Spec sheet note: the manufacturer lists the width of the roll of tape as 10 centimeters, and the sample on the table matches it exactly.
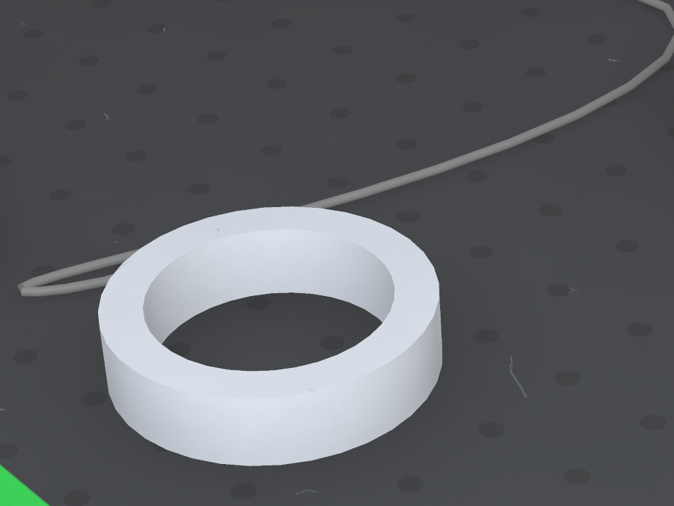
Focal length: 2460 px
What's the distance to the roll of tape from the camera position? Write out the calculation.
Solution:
True span ≈ 10.0 cm (from the question)
Endpoints: (104, 357), (440, 315)
Span in pixels = √((440 - 104)² + (357 - 315)²) = 339 px
Distance from the camera = focal length × true span / span in pixels = 2460 × 10.0 / 339 = 72.6 cm
